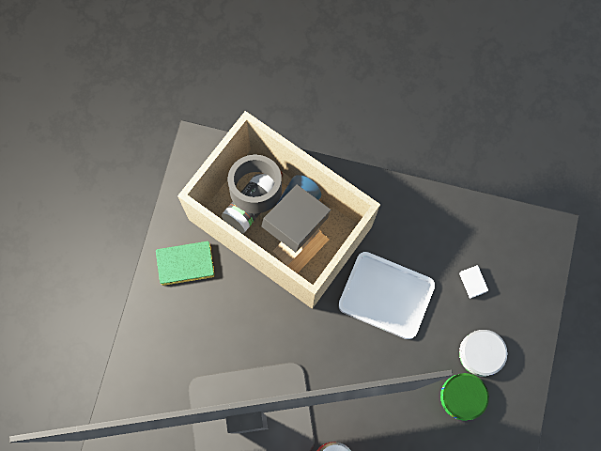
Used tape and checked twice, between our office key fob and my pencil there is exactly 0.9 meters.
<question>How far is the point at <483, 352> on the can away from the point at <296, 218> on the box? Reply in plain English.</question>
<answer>Somewhere around 0.43 meters.</answer>
